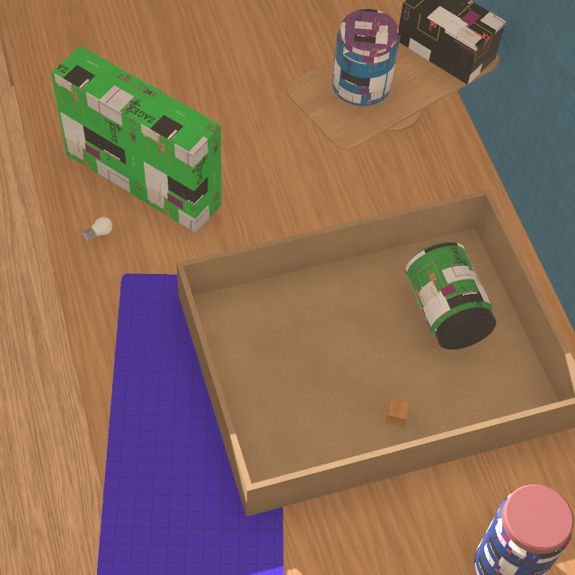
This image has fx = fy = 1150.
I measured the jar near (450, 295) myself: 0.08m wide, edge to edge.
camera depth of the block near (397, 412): 1.4m.
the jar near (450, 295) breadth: 0.08m.
